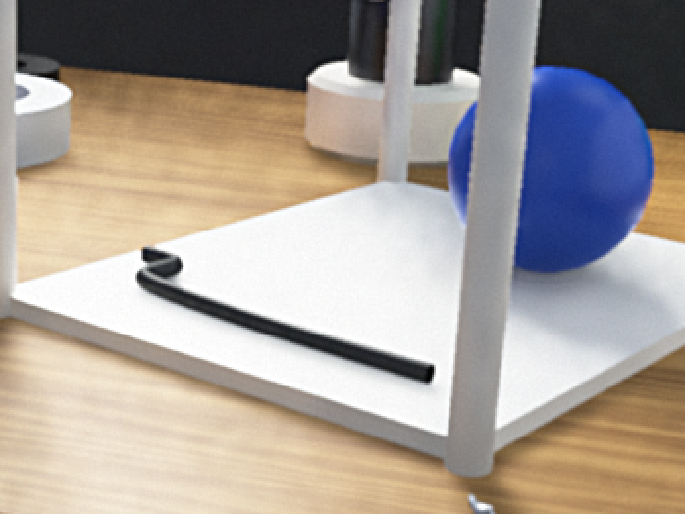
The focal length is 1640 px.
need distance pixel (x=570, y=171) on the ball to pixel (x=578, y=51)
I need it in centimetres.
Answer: 54.8 cm.
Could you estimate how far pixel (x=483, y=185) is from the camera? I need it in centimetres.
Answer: 39.9 cm.
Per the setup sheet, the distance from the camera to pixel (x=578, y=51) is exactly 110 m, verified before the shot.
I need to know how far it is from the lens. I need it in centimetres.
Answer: About 107 cm, going by the photo. Is 110 m a typo?
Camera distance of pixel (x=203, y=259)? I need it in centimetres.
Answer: 56.6 cm.
